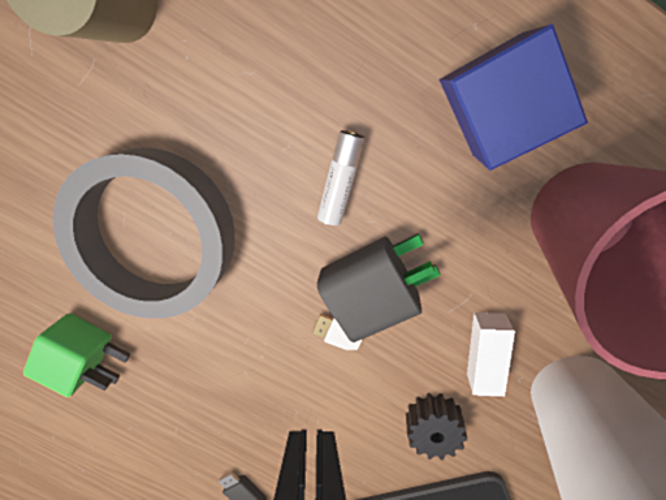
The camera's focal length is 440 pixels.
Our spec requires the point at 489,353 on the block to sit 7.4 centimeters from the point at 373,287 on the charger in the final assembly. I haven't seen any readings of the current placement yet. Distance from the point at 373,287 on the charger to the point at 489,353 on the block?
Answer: 8.4 centimeters
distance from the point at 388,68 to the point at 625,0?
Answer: 11.2 centimeters
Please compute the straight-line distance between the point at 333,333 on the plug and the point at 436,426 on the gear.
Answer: 8.9 centimeters
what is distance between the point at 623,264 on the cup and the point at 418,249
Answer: 10.6 centimeters
